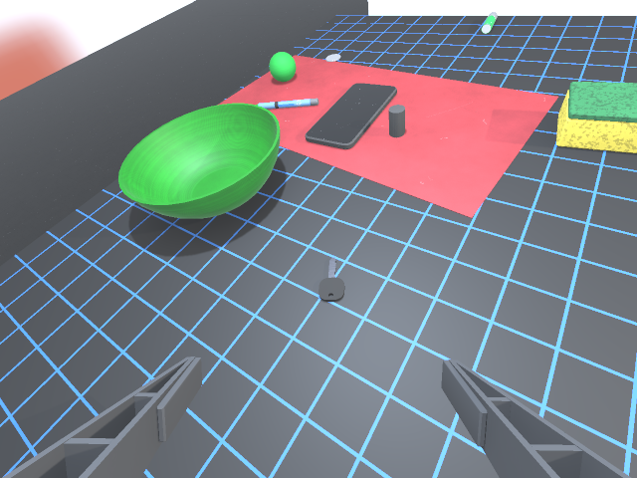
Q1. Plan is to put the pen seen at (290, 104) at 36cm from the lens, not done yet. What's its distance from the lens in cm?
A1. 47.6cm

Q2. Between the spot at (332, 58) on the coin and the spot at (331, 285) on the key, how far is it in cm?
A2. 45.4cm

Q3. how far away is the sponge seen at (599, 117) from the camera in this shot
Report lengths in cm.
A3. 29.5cm

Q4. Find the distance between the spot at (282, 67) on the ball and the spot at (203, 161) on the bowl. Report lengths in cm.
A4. 21.5cm

